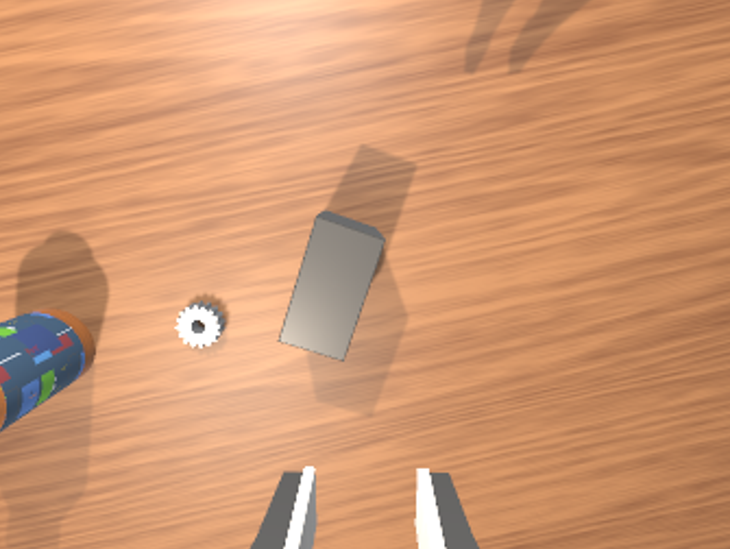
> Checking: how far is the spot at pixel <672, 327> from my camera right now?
Roughly 36.5 centimeters.
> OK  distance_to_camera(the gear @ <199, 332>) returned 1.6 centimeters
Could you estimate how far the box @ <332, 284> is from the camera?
The box @ <332, 284> sits about 25.5 centimeters away.
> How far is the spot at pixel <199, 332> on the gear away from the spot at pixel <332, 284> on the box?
Around 13.9 centimeters, point to point.
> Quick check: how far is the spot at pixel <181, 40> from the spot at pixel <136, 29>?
2.8 centimeters
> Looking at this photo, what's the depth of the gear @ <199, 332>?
1.6 centimeters can't be right. It looks like about 34.2 centimeters.
